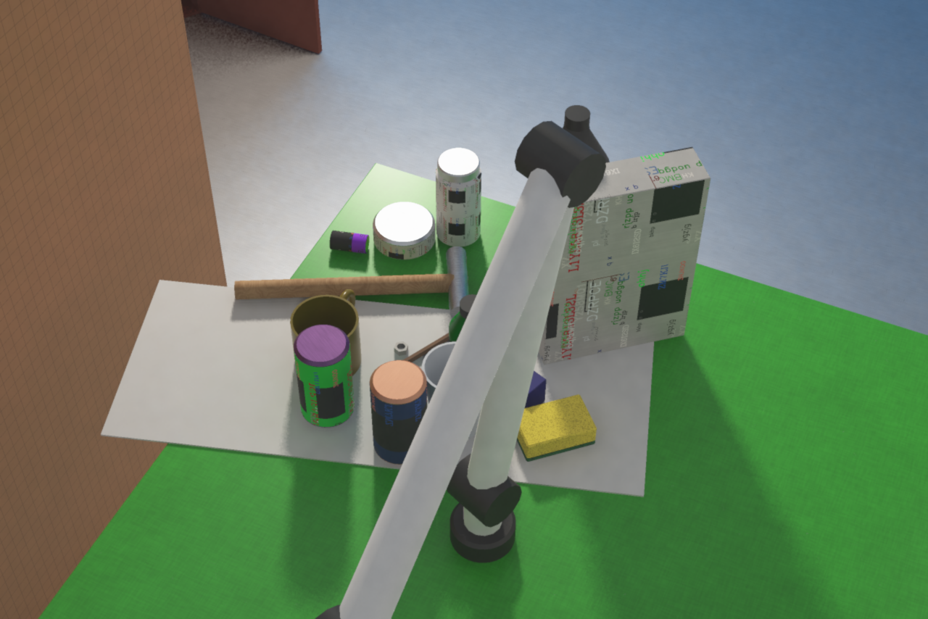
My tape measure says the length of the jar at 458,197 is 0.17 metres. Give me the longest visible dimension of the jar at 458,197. 0.17 metres
